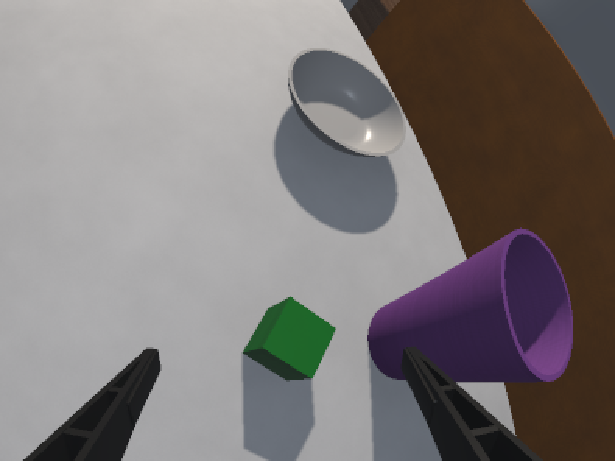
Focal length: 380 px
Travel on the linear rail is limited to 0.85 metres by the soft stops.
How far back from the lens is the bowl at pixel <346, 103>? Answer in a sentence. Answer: The distance between the lens and the bowl at pixel <346, 103> is 0.319 metres.
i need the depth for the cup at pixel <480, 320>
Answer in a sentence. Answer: The cup at pixel <480, 320> has a depth from the camera of 0.155 metres.
